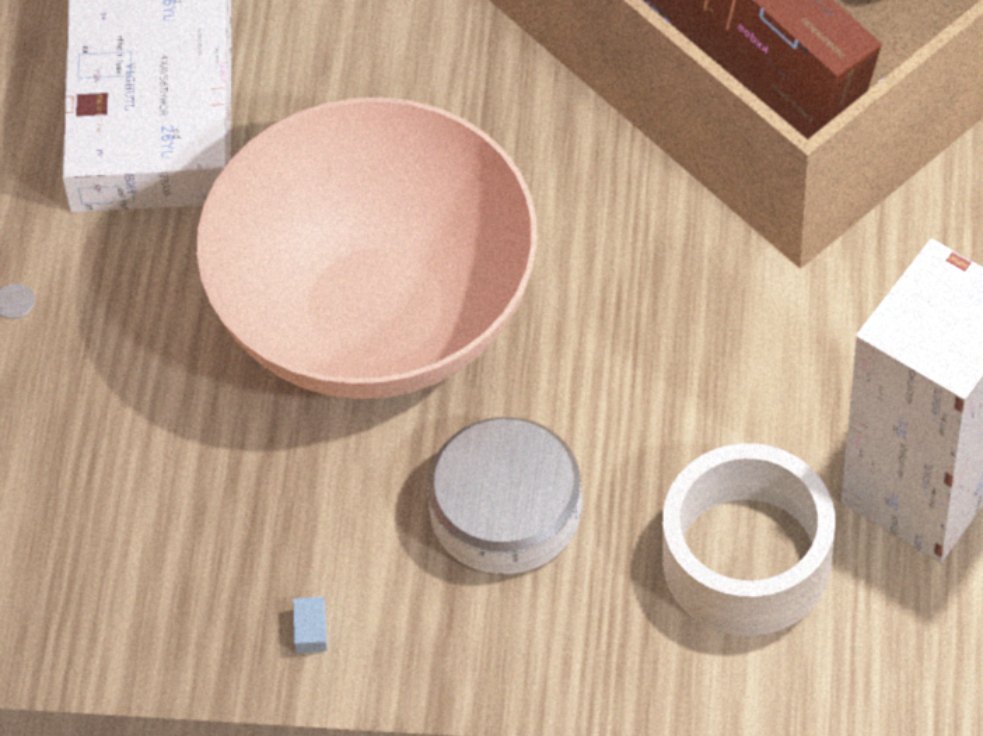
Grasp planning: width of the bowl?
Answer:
0.19 meters
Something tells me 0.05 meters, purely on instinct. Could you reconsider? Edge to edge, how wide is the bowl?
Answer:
0.19 meters
